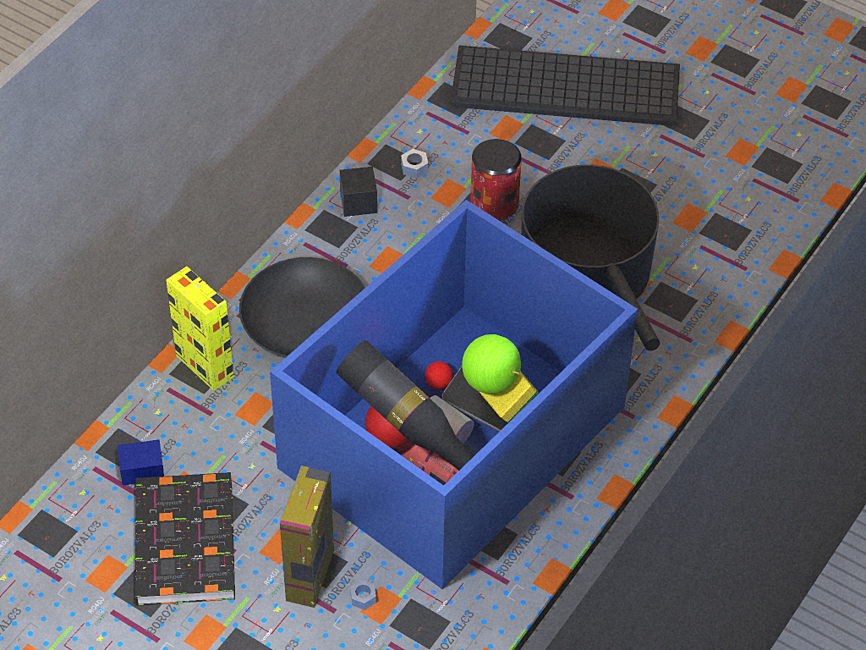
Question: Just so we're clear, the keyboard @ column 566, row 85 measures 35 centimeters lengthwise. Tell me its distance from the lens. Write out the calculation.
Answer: Physical size = 35.0 cm (given)
Opposite edges: (454, 76), (677, 95)
Apparent size = sqrt((677 - 454)**2 + (95 - 76)**2) = 224 px
Focal length ~ 2190 px
Depth = focal length * physical size / apparent size = 2190 * 35.0 / 224 = 342.2 cm
